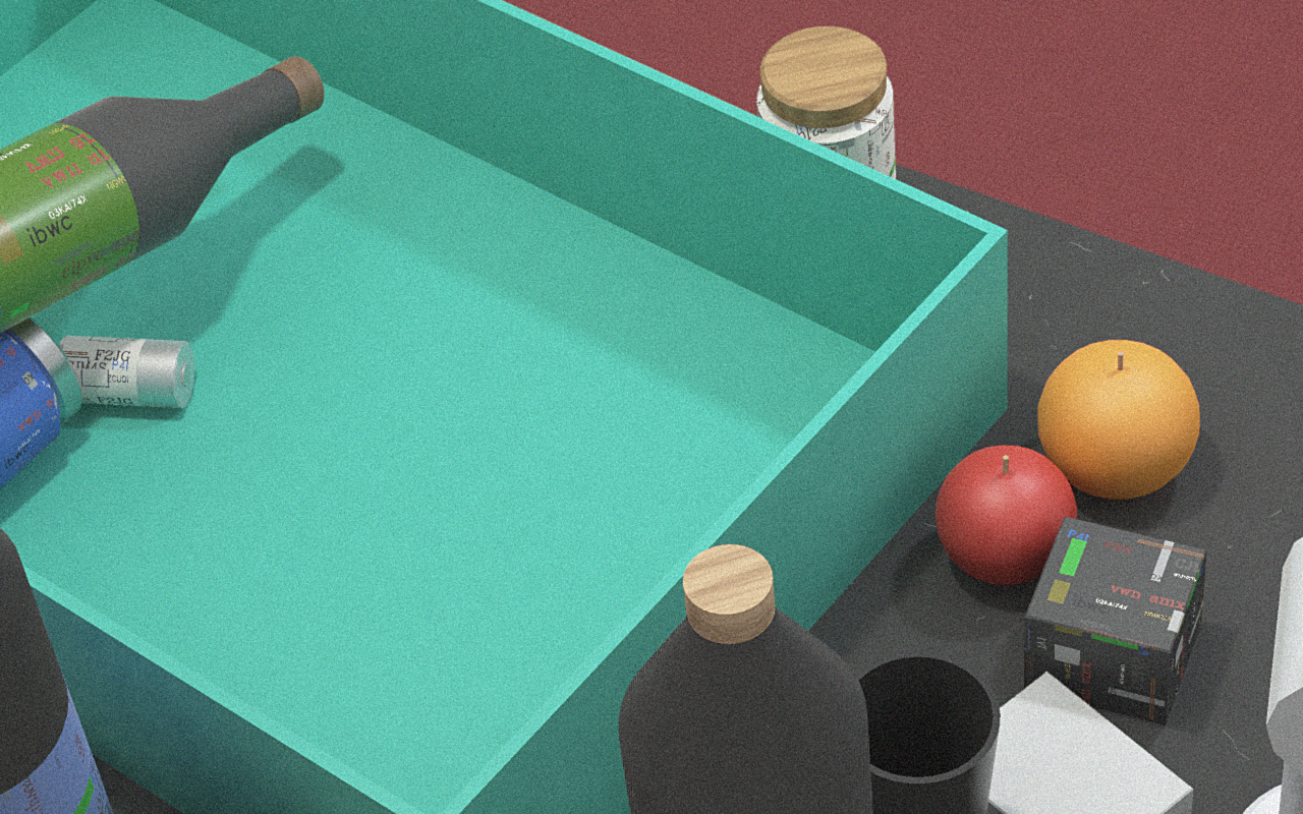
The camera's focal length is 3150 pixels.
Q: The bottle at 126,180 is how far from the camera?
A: 4.9 feet
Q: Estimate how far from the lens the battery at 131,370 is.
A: 5 feet
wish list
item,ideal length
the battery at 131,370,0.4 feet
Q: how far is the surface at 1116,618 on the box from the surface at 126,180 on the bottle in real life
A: 1.7 feet
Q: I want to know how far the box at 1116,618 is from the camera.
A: 4.4 feet
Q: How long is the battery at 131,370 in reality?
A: 0.2 feet
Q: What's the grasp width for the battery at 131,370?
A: 0.1 feet
